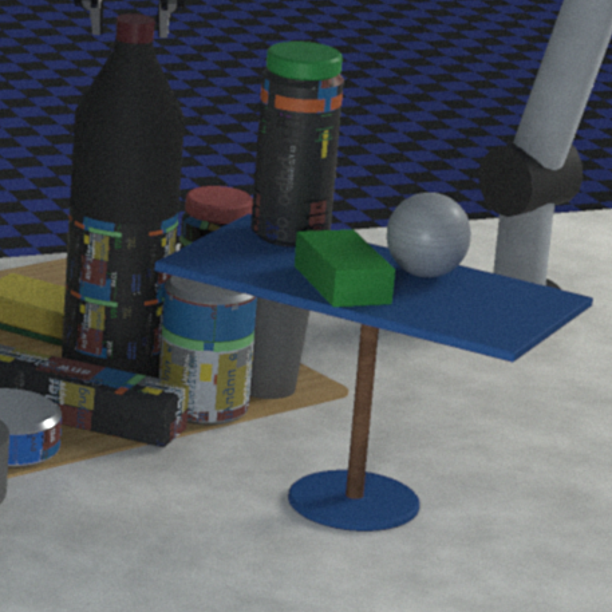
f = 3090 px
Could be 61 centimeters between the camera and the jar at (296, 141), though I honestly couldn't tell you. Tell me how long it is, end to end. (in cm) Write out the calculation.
Distance ≈ 232.7 cm
Opposite edges: (288, 245), (305, 42)
Apparent span = sqrt((305 - 288)^2 + (245 - 42)^2) = 204 px
Physical span = distance * apparent span / focal length = 232.7 * 204 / 3090 = 15.4 cm
